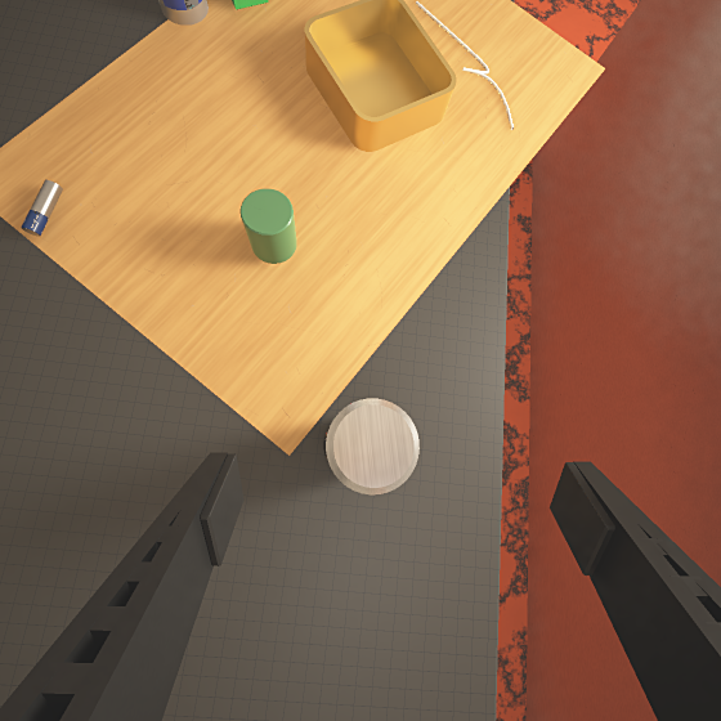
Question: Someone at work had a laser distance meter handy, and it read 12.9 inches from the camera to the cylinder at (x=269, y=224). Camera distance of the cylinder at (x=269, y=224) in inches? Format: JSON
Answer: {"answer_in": 12.9}

